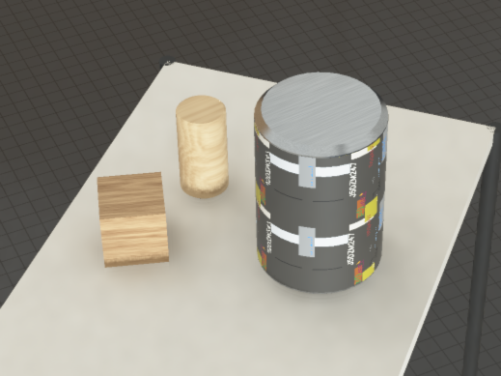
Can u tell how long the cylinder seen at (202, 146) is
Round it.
Estimated 6 centimeters.
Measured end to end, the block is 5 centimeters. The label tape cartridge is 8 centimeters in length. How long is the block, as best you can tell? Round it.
That's given as 5 centimeters.
